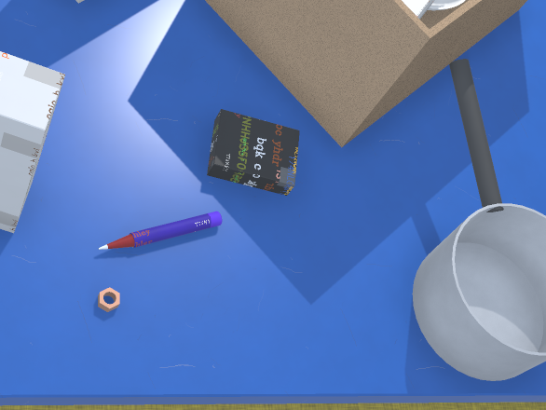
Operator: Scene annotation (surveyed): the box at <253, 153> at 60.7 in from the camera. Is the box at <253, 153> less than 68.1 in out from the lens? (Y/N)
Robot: Y
